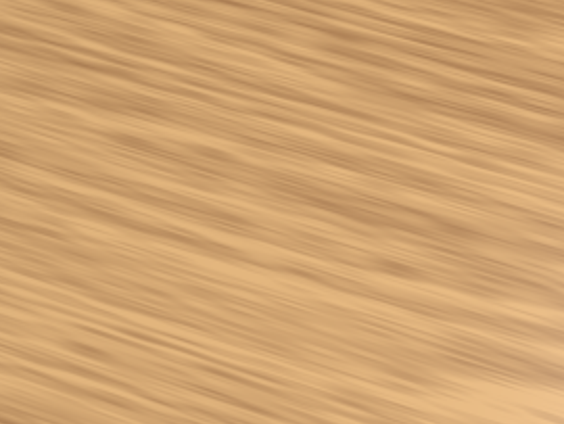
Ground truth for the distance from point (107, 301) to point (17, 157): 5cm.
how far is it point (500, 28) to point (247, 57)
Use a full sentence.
Point (500, 28) and point (247, 57) are 7cm apart.

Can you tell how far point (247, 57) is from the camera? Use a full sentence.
The depth at point (247, 57) is 26.6cm.

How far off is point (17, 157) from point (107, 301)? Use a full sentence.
A straight line from point (107, 301) to point (17, 157) would be 5cm long.

